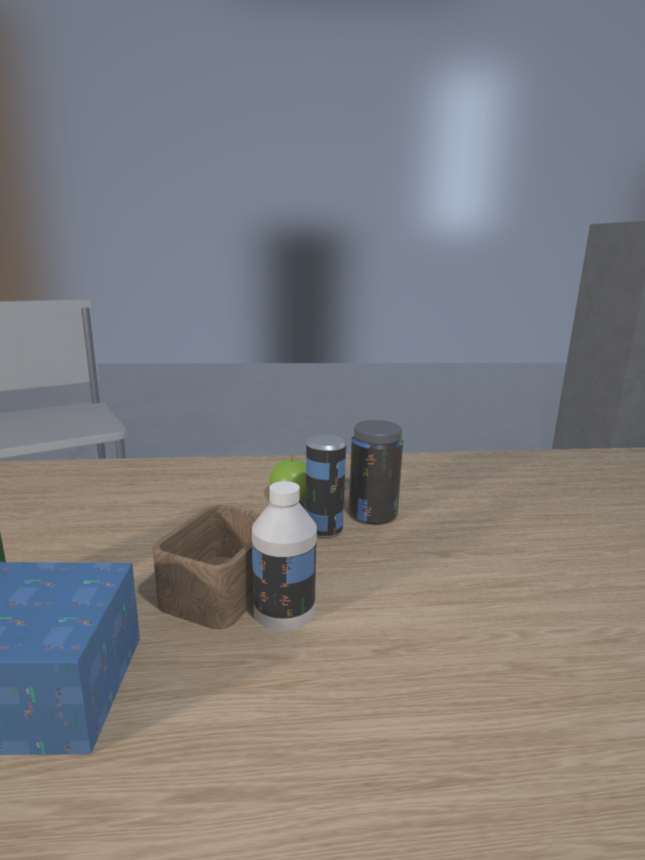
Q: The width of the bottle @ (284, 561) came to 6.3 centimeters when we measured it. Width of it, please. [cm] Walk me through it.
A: Real size = 6.3 cm, as given
No estimate is needed, so the answer is 6.3 cm.
